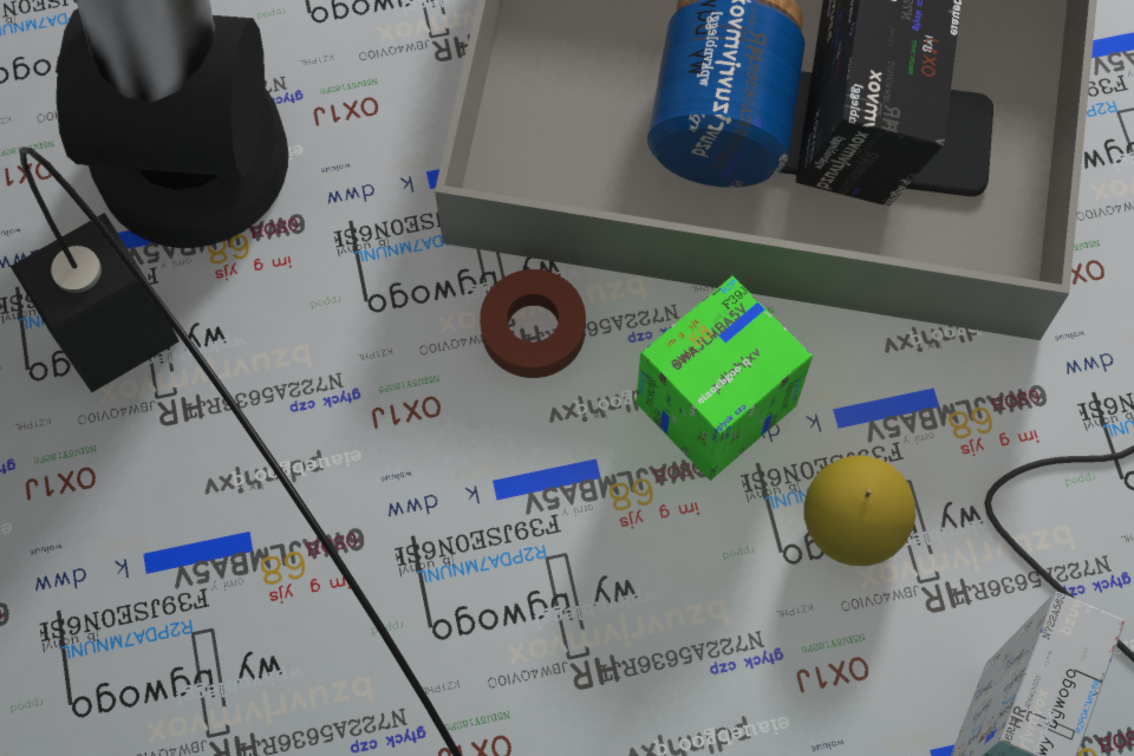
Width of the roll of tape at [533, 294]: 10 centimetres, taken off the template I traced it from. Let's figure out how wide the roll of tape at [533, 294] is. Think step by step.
True size: about 10.0 cm (given)
Answer: 10.0 cm
